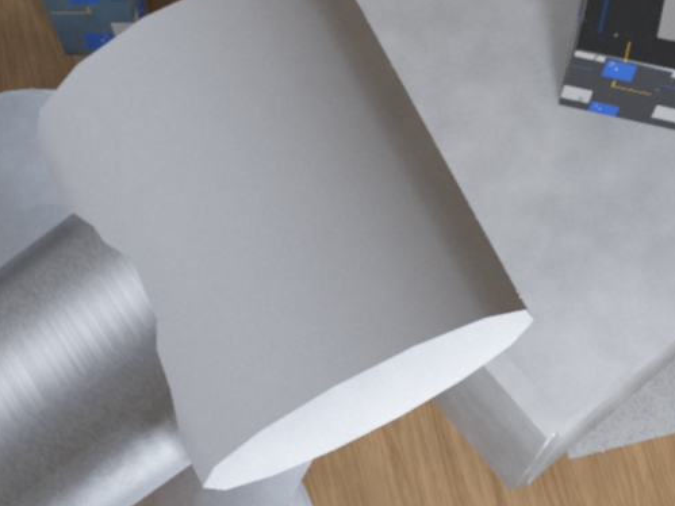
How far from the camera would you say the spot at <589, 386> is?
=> 87.5 centimeters.
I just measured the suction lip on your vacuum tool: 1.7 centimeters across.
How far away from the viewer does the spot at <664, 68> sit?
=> 83.5 centimeters.
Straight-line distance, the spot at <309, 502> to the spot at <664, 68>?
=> 36.4 centimeters.
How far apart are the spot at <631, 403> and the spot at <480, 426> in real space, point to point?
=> 13 centimeters.
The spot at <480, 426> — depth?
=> 100.7 centimeters.
